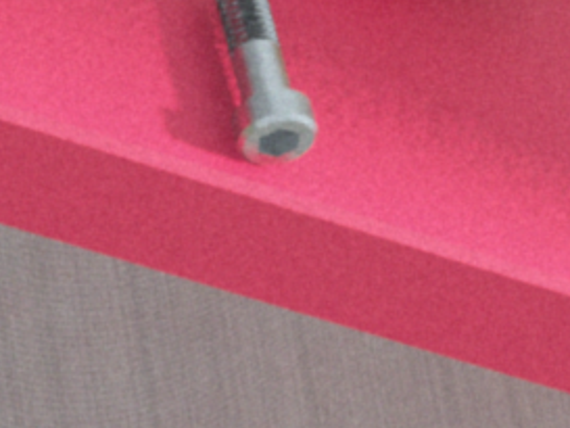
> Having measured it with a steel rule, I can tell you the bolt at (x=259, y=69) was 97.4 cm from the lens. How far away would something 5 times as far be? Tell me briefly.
It works out to 487 cm.
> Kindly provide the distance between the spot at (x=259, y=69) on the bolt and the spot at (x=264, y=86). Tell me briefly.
Straight line: 0.4 cm.
